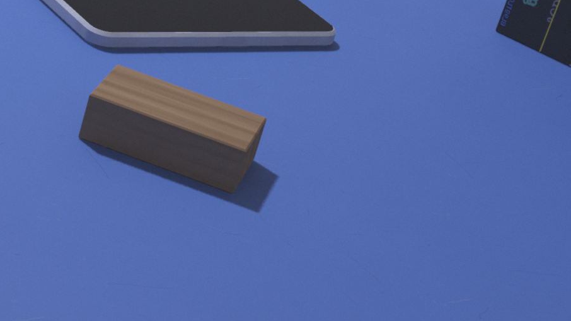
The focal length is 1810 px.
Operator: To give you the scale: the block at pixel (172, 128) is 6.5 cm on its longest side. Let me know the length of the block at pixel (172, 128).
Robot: 6.5 cm
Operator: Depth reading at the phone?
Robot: 78.1 cm
